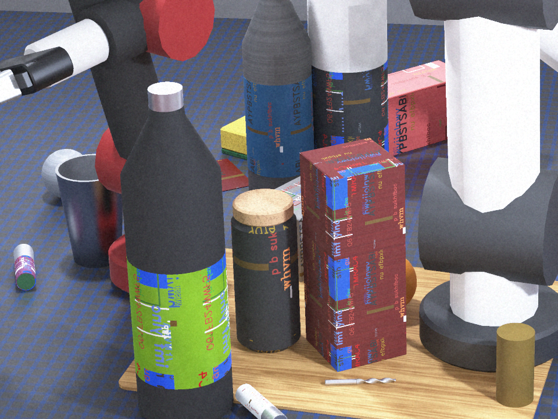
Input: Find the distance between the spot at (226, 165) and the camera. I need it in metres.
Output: roughly 2.25 m
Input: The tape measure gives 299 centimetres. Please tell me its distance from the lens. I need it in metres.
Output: 2.99 m
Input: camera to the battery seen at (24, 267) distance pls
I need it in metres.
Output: roughly 2.63 m
